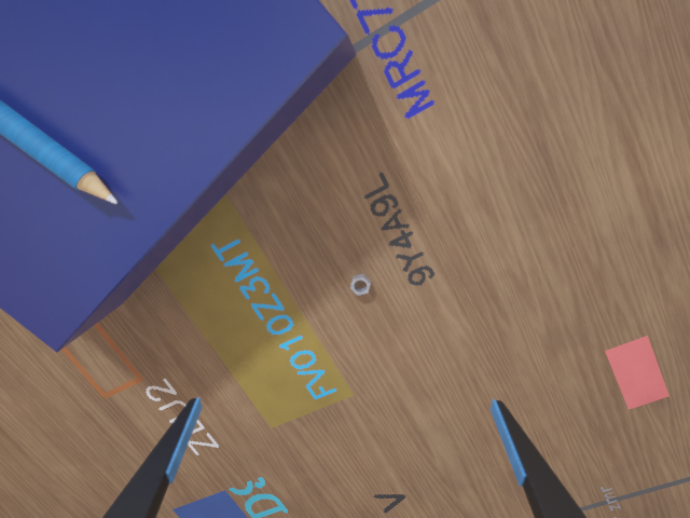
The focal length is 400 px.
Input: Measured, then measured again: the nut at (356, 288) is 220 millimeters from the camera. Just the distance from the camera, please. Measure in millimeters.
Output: 220
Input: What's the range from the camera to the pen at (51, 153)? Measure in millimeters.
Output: 147
